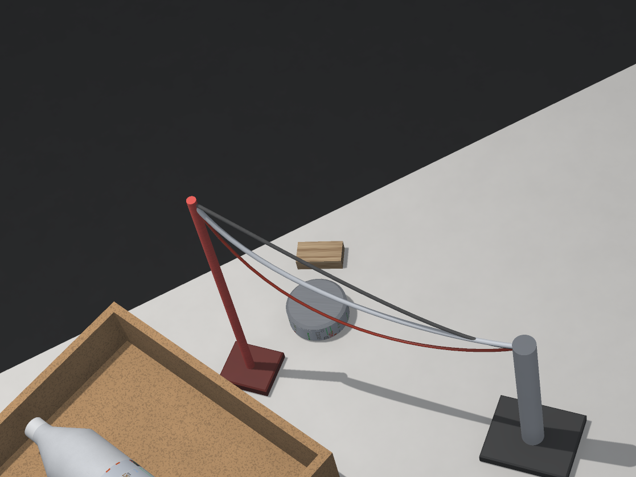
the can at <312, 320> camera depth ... 2.13 m.
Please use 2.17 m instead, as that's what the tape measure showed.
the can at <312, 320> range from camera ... 2.17 m.
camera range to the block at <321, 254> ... 2.26 m.
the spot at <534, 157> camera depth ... 2.32 m.
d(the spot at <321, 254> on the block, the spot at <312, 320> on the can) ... 0.13 m.
